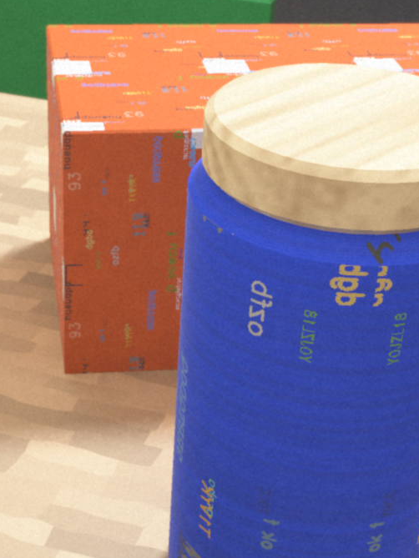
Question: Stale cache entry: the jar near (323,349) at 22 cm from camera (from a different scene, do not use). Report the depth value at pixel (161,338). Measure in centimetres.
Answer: 42.9 cm

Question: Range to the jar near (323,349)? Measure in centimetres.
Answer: 26.4 cm

